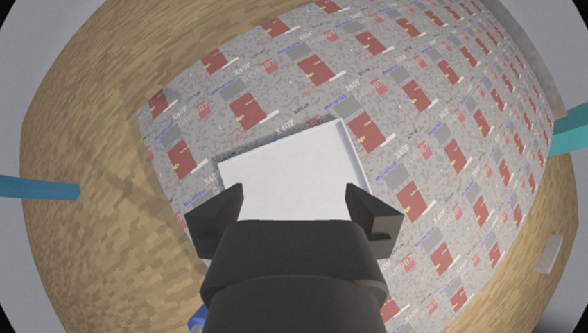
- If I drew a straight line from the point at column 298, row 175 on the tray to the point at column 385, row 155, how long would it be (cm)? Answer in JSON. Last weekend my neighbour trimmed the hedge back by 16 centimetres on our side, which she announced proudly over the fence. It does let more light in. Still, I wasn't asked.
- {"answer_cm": 20}
